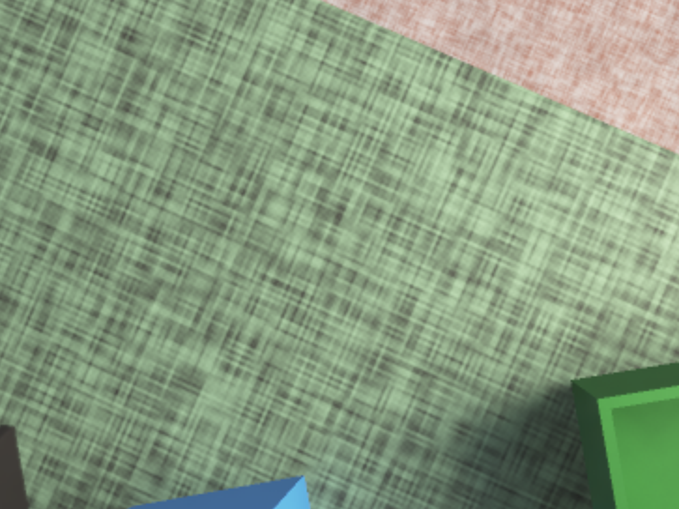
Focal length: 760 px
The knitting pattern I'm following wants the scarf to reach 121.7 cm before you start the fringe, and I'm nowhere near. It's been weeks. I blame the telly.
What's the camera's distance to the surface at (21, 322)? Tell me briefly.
I'd say 23.2 cm.
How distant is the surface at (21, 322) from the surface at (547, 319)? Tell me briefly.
Approximately 15.1 cm.
